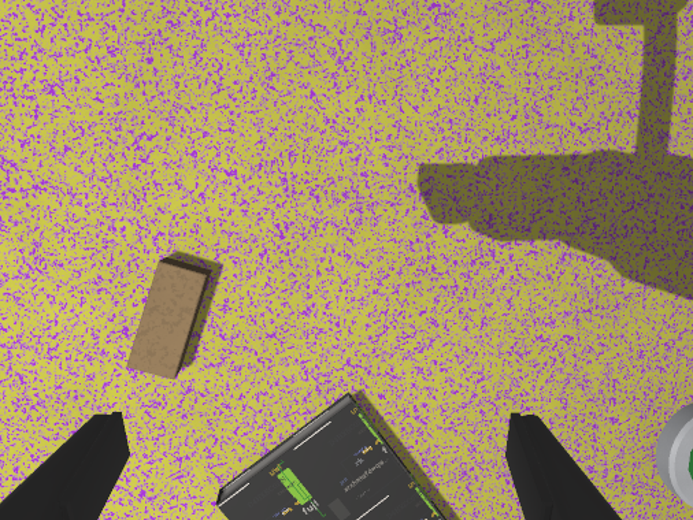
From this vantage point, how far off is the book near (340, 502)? 43.7 cm
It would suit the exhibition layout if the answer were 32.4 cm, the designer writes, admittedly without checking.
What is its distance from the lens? 43.7 cm
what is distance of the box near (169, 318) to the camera 40.5 cm
